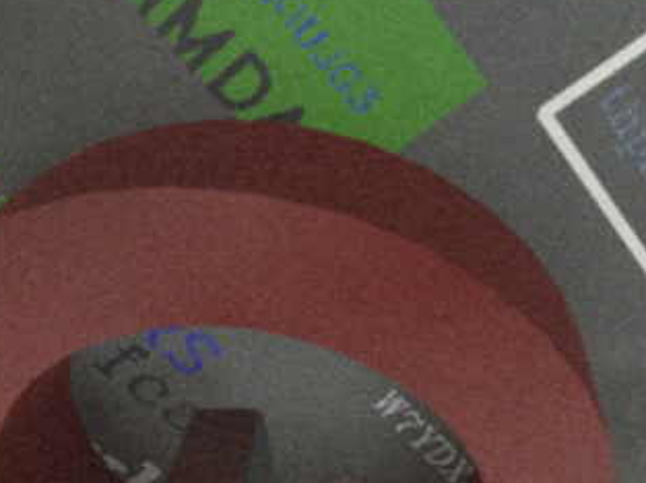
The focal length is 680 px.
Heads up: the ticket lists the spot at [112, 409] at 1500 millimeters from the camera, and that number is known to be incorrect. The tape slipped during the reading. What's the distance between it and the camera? Roughly 133 millimeters.
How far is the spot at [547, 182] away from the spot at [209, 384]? Roughly 70 millimeters.
